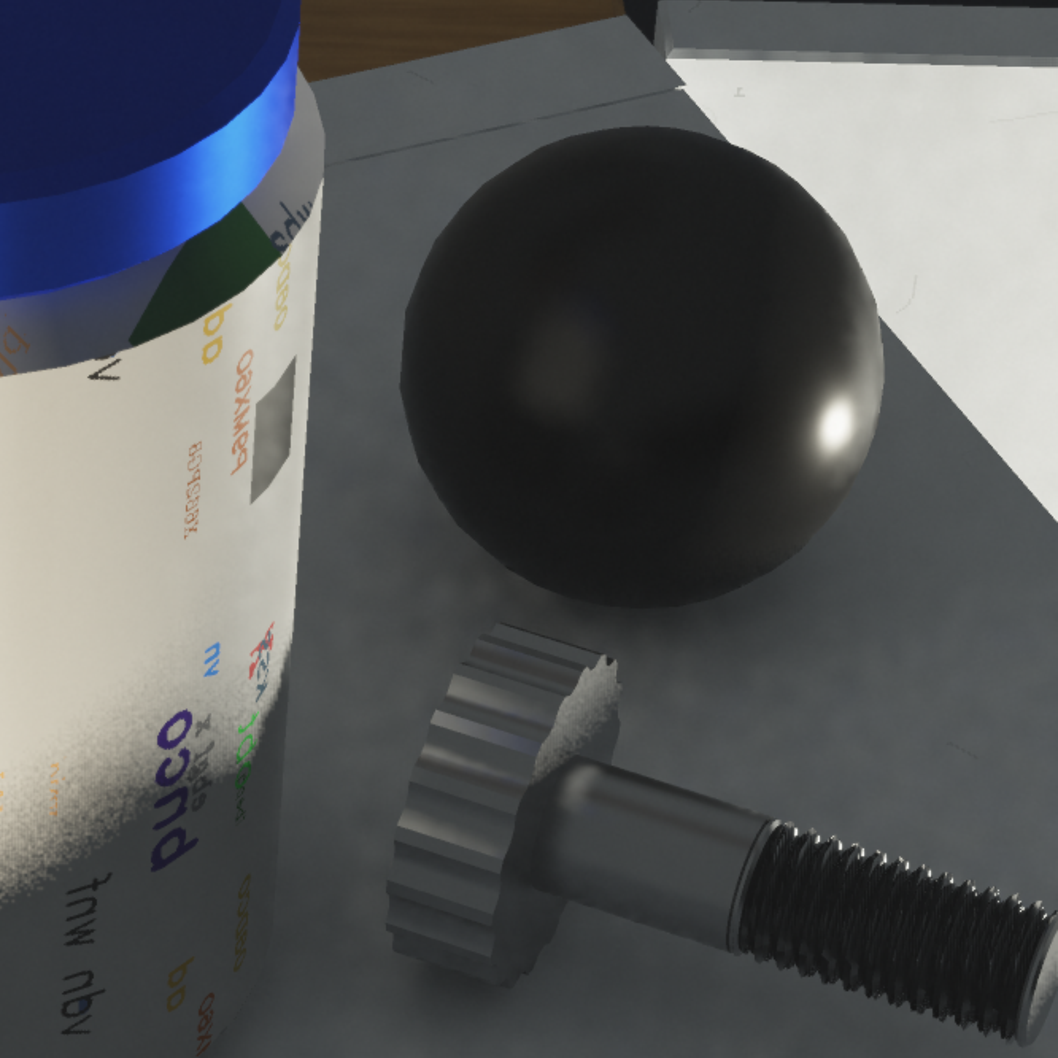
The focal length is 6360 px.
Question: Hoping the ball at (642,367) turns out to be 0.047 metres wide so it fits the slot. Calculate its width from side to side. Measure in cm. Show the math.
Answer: Distance ~ 73.8 cm
Edge pixels: (472, 537), (811, 197)
Span in pixels = sqrt((811 - 472)**2 + (537 - 197)**2) = 480 px
Real span = distance * span in pixels / focal length = 73.8 * 480 / 6360 = 5.6 cm
